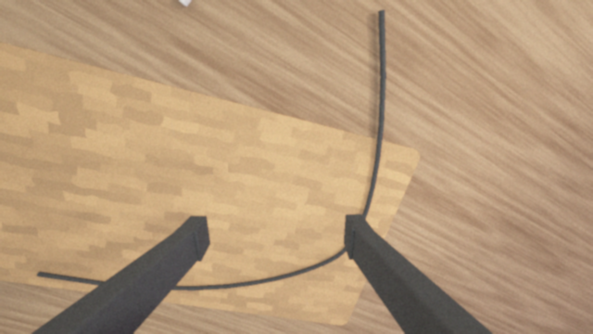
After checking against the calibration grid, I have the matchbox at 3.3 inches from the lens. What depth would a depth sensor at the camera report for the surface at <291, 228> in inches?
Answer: About 9.9 inches
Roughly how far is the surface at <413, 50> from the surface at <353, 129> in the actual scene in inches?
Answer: About 3.2 inches
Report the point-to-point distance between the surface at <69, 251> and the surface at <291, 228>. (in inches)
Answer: About 8.9 inches
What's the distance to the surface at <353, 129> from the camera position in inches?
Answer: About 8.8 inches
